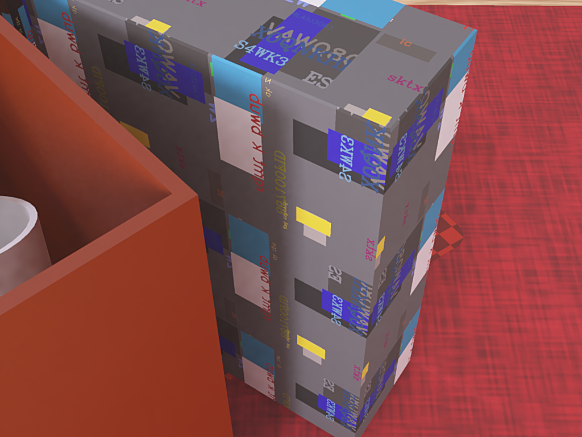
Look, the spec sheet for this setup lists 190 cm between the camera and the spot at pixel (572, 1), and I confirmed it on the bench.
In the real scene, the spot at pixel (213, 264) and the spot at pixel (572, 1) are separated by 179.8 cm, point to point.
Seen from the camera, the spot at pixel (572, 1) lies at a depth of 190 cm.
